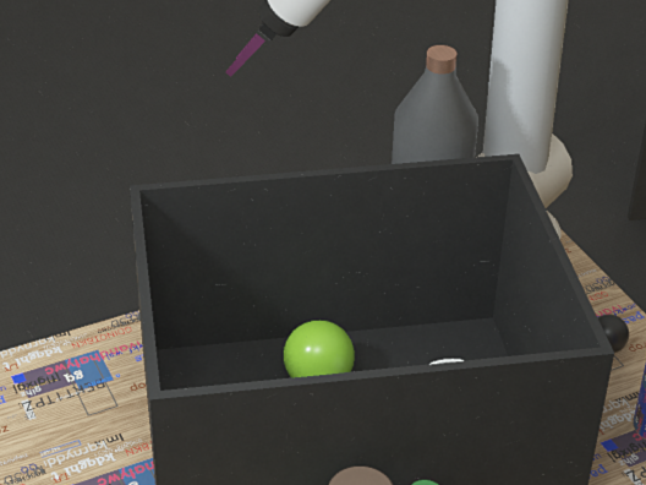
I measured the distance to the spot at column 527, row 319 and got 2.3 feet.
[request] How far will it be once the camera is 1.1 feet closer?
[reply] 1.2 feet.
